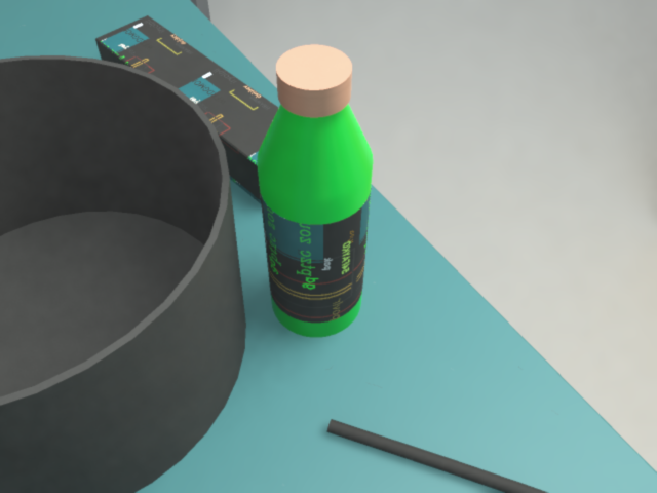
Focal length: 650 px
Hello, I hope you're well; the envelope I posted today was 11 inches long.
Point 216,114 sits 16.8 inches from the camera.
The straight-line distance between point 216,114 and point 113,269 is 4.8 inches.
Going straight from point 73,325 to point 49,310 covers 0.7 inches.
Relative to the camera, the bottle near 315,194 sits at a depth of 10.9 inches.
